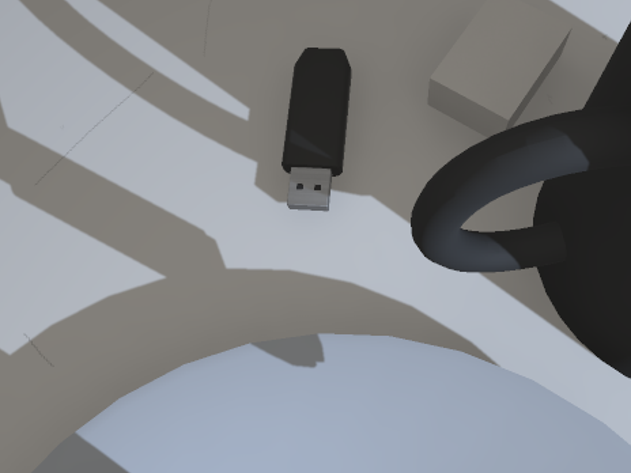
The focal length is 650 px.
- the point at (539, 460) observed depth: 155 millimeters.
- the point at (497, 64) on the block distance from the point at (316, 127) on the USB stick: 56 millimeters.
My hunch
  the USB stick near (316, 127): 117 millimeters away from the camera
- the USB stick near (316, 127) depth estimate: 194 millimeters.
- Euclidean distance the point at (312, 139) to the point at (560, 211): 75 millimeters.
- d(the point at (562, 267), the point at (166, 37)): 148 millimeters.
